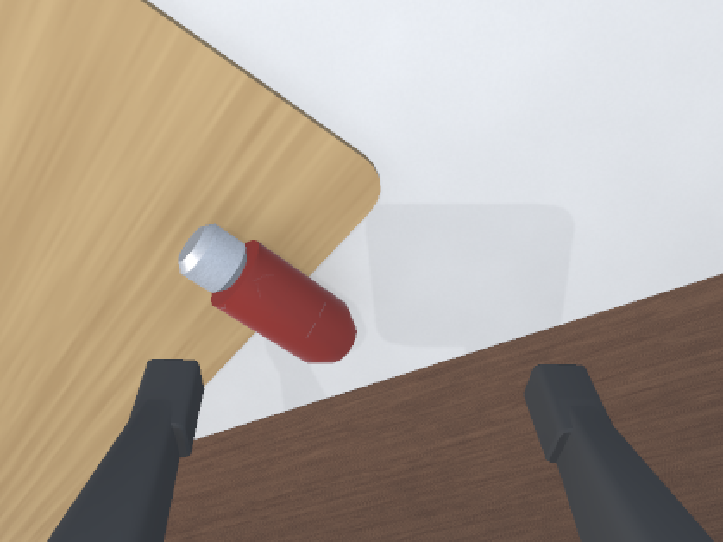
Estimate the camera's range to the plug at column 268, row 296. 14.2 centimetres.
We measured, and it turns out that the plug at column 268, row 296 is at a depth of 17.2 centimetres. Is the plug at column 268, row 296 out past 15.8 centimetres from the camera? Yes.
